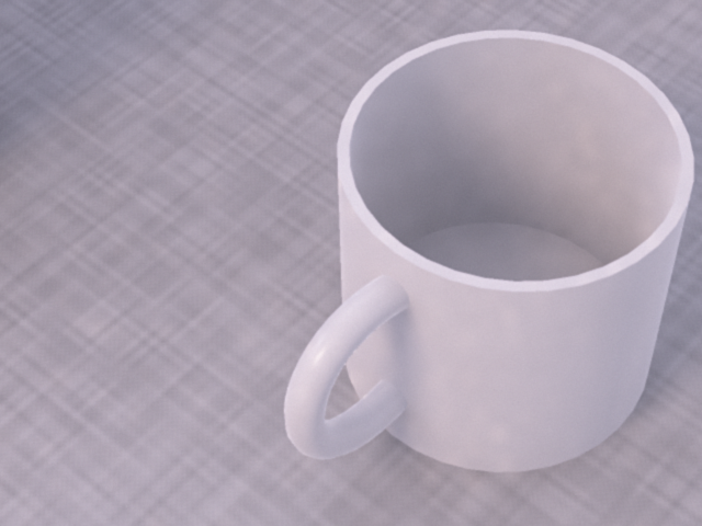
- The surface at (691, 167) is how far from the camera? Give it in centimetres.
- ~37.7 centimeters
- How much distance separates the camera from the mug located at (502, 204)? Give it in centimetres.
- ~45.9 centimeters
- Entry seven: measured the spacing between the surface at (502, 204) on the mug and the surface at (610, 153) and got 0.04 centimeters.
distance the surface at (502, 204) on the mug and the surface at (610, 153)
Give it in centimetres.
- It looks closer to 4.7 centimeters, so I'd double-check that 0.04 centimeters.
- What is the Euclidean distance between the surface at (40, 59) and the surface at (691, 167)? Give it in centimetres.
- ~24 centimeters
